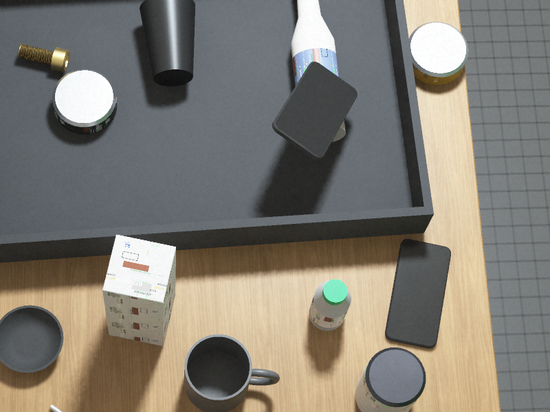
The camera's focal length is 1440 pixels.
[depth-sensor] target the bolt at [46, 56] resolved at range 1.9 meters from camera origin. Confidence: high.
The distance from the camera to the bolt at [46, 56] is 1.9 meters.
